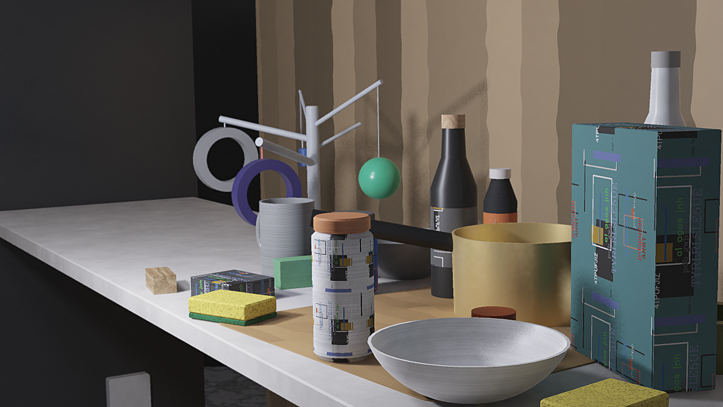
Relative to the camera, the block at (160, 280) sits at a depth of 1386 millimeters.
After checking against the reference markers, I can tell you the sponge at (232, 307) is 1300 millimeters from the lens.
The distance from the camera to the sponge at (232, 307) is 1300 millimeters.
